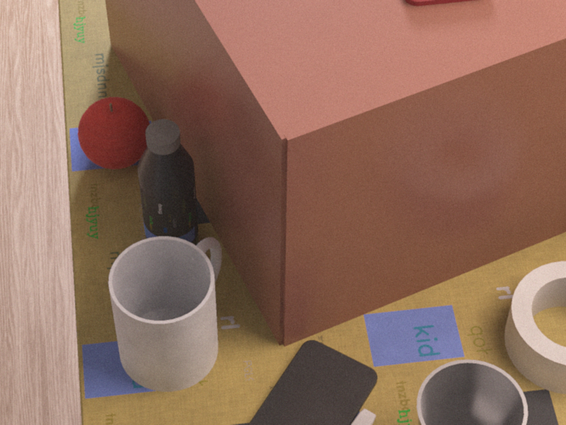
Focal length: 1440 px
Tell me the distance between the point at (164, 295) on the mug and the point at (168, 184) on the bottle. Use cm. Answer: 10.7
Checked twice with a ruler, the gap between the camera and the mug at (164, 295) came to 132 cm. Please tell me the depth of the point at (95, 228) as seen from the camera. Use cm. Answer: 139.7
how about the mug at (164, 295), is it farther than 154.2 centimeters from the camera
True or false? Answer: False
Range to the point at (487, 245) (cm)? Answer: 134.7
